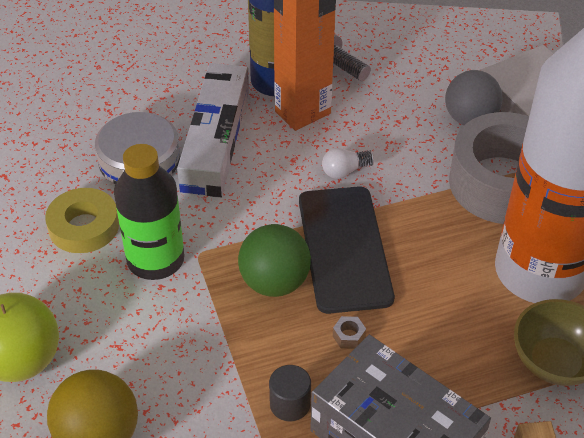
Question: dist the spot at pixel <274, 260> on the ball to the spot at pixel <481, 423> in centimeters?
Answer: roughly 23.2 cm

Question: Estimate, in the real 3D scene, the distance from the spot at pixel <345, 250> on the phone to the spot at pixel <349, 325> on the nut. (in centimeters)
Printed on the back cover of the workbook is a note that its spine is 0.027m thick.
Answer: roughly 8.6 cm

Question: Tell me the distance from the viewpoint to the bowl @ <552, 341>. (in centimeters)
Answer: roughly 92.3 cm

